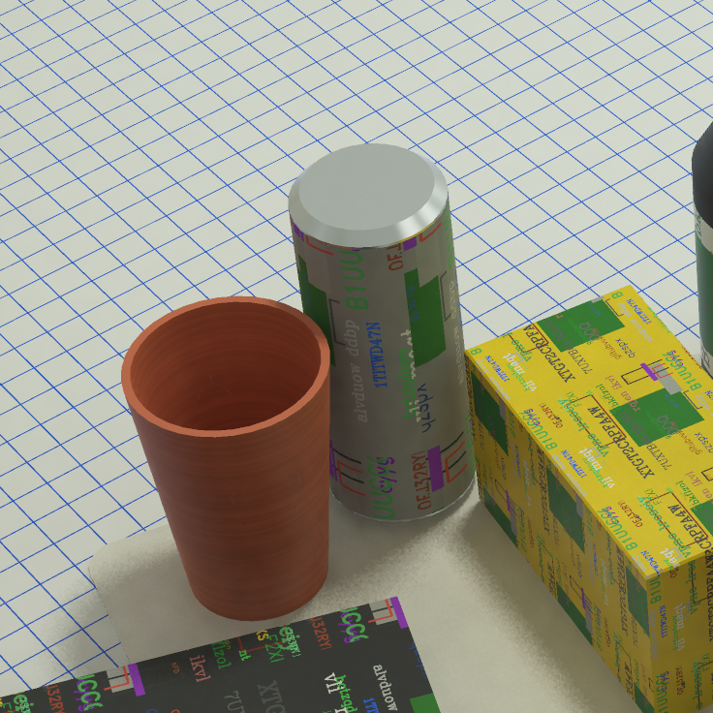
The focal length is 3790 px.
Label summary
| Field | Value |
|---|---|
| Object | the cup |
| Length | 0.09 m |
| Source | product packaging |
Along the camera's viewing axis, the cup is 1.01 m out.
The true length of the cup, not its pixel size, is 0.09 m.
